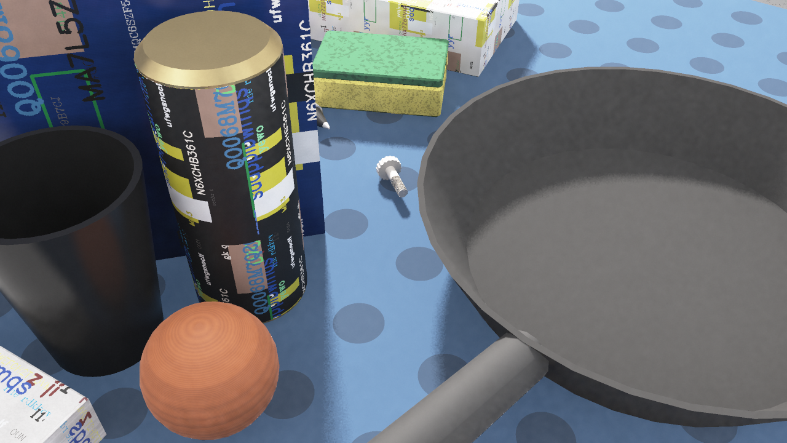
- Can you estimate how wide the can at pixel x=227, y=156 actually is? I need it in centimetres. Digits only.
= 5.1
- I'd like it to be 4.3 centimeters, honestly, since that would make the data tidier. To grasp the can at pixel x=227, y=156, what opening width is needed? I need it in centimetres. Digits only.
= 5.1
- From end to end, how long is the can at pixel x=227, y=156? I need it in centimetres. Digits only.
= 13.7
